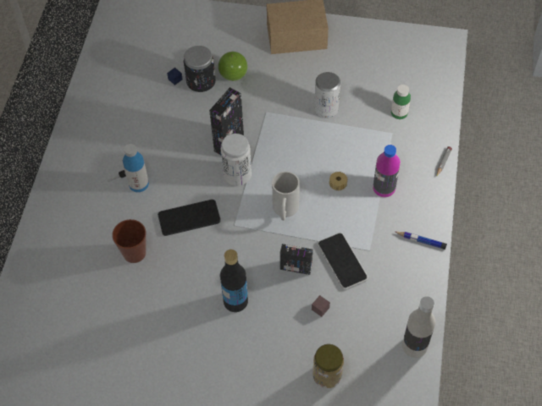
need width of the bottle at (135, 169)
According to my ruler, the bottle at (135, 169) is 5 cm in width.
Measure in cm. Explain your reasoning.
Actual span = 5.0 cm, as given
So the width is 5.0 cm.
